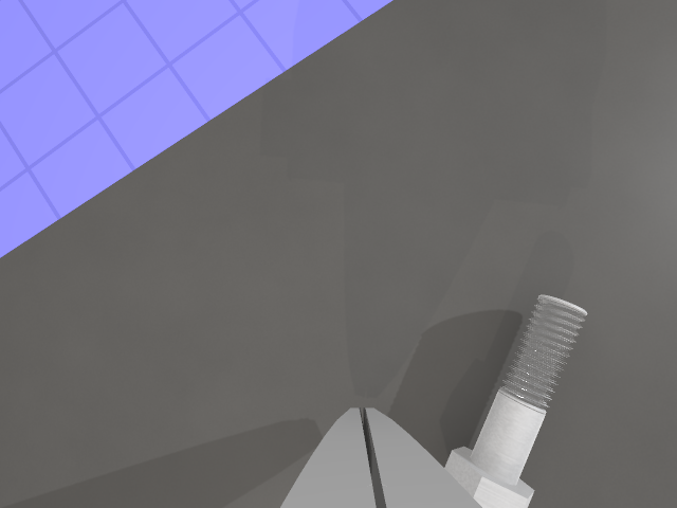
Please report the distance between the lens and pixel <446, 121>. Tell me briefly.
Measured from the camera, pixel <446, 121> is 16.2 centimetres away.
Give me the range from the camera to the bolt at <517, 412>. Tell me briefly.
The camera is separated from the bolt at <517, 412> by 13.2 centimetres.
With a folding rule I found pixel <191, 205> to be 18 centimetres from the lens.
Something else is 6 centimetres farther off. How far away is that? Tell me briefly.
That comes to 24 centimetres.
